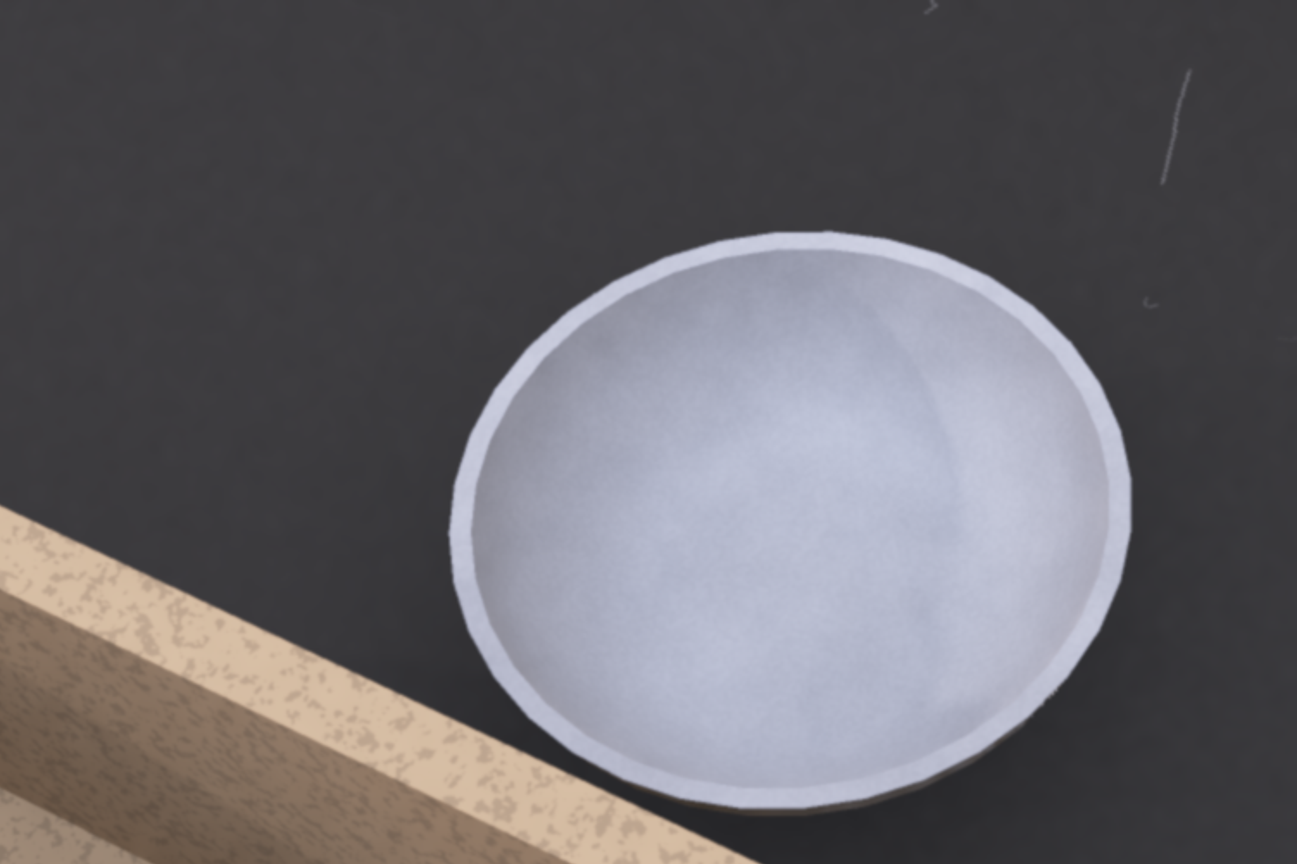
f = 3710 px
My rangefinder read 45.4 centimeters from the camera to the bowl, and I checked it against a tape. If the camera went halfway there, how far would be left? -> 22.7 centimeters
